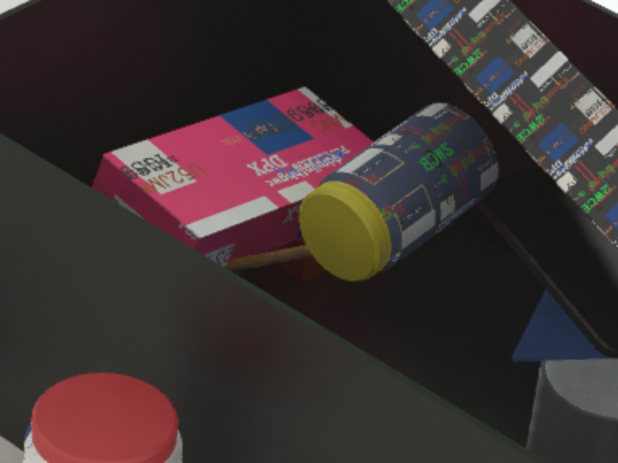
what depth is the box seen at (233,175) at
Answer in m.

1.84m

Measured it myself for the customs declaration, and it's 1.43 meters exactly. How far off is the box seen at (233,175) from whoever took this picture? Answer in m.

1.43m

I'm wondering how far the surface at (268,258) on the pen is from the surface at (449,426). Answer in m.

0.26m

